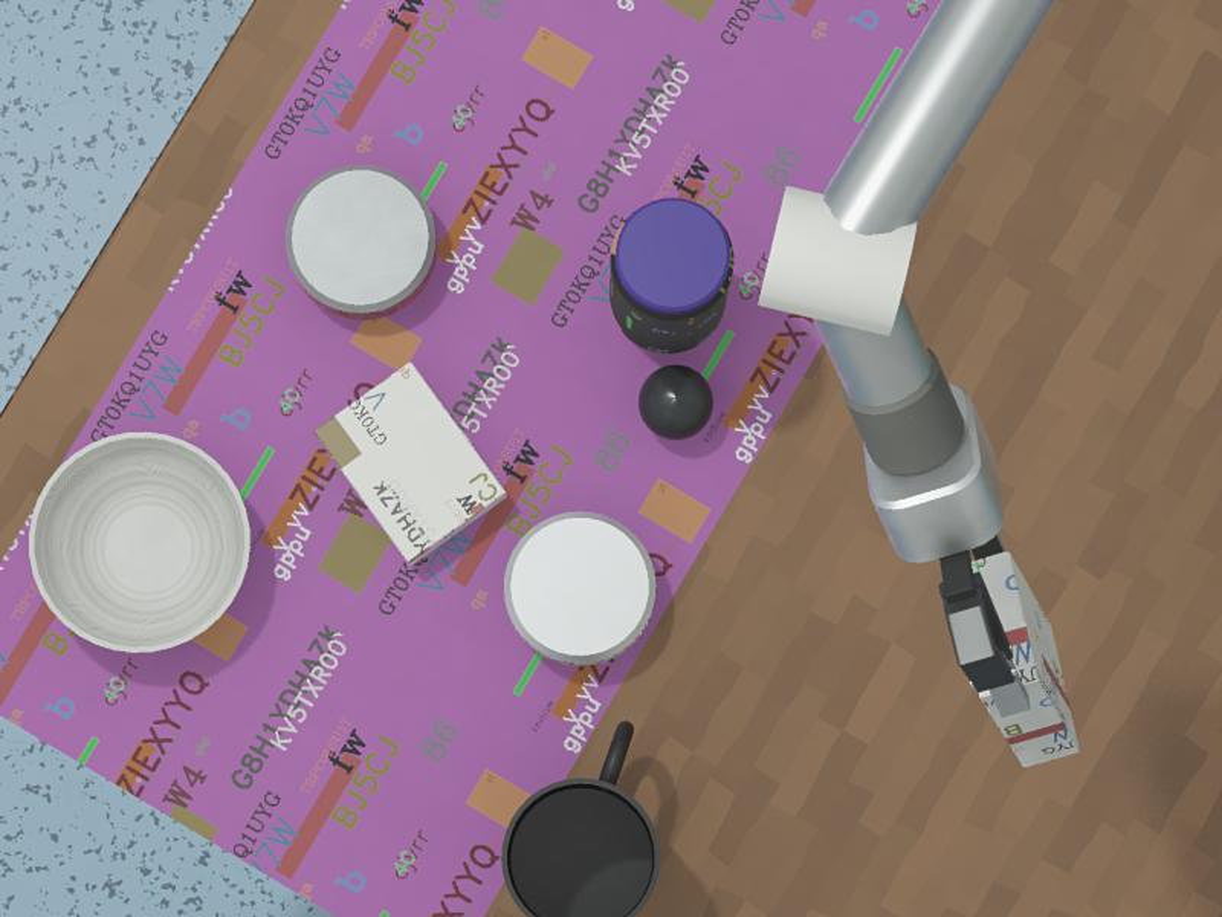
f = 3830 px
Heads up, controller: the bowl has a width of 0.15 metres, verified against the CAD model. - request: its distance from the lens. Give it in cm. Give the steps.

Actual span = 15.0 cm (as stated)
Endpoints: (29, 542), (249, 542)
Span in the image = 249 − 29 = 220 px
Distance = focal length × actual span ÷ span in the image = 3830 × 15.0 ÷ 220 = 261.1 cm
